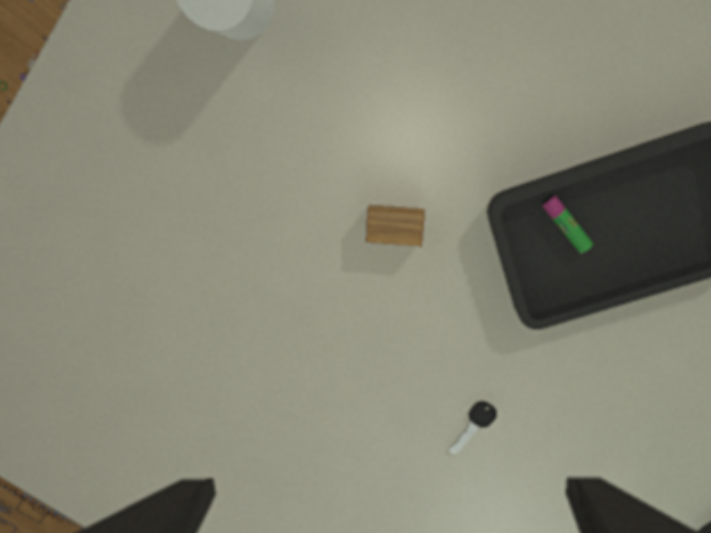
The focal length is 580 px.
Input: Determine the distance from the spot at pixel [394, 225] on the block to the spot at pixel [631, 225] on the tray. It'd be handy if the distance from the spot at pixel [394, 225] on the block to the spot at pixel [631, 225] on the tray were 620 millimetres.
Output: around 163 millimetres
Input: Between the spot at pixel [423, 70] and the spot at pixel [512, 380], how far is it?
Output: around 229 millimetres
